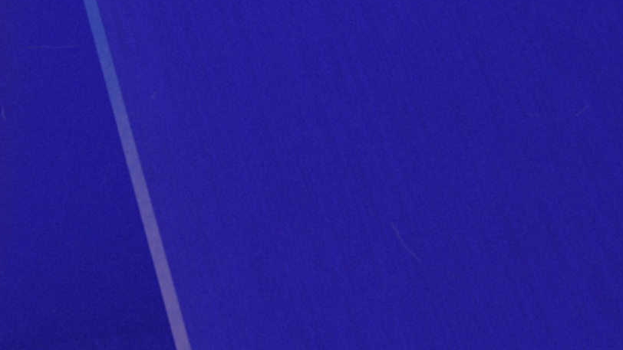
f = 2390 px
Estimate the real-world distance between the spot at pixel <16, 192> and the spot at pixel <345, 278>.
About 24.8 cm apart.

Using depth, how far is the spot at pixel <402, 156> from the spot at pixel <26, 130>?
I get 22.4 cm.

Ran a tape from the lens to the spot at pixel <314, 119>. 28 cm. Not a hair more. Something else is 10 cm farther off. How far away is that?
That comes to 38 cm.

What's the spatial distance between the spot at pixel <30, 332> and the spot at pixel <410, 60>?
It comes to 26.5 cm.

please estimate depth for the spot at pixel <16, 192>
It's 50.2 cm away.

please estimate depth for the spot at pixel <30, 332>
53.7 cm.

